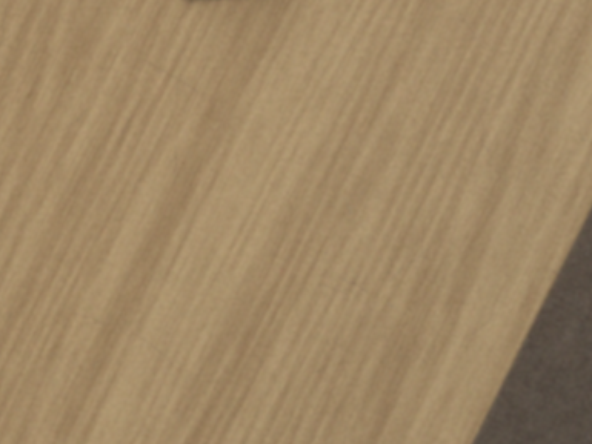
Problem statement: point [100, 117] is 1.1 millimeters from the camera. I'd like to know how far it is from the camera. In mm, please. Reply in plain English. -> About 334 millimeters, going by the photo. Is 1.1 millimeters a typo?
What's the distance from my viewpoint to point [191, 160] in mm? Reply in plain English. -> Somewhere near 341 millimeters.
